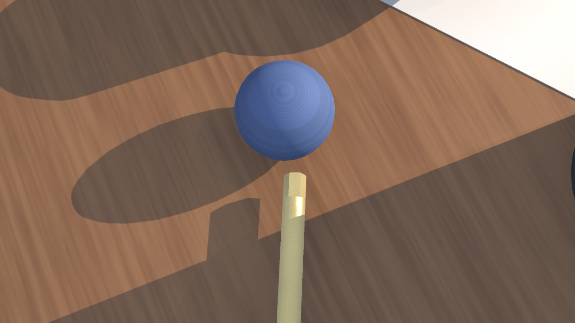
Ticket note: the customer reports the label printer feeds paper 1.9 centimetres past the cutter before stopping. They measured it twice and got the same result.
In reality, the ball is 4 centimetres wide.
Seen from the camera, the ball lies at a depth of 22 centimetres.
